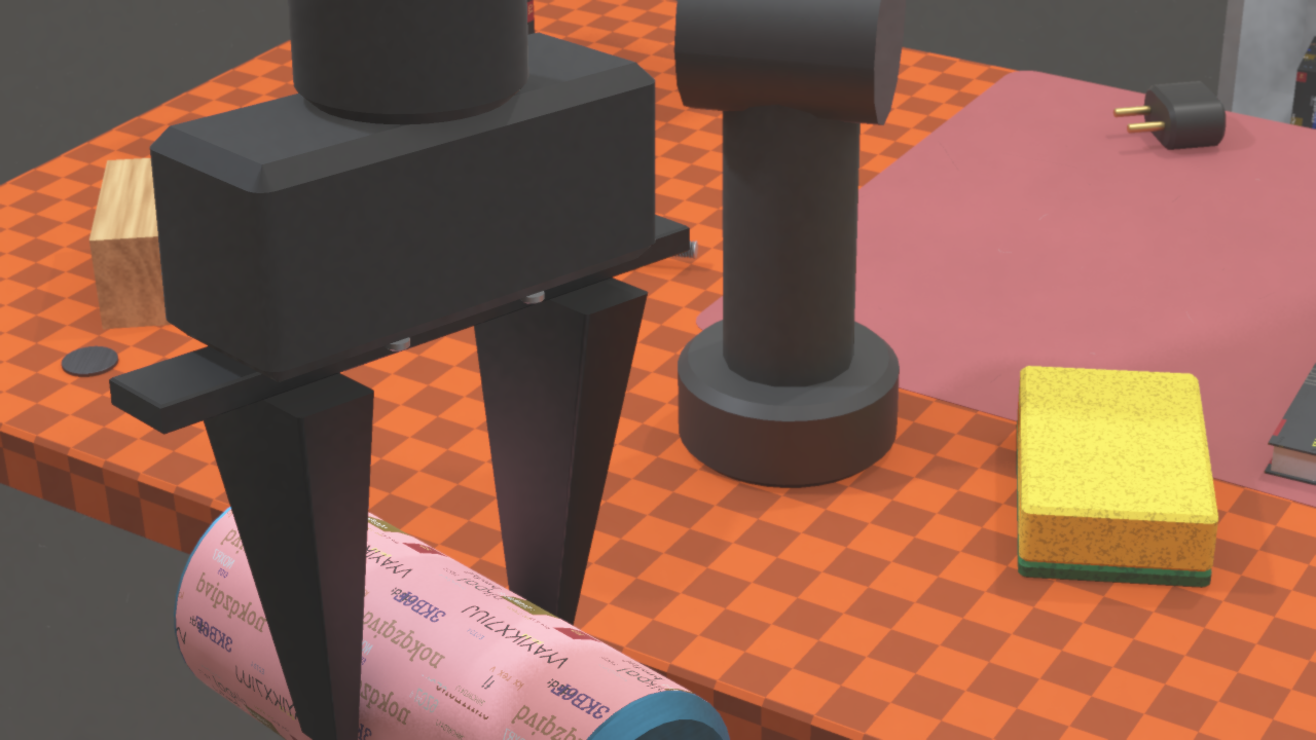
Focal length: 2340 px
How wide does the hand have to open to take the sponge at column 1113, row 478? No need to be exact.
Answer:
7 centimetres
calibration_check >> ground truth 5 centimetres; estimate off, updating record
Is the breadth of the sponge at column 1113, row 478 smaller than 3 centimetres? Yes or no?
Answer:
No
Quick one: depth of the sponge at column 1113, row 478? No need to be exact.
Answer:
61 centimetres
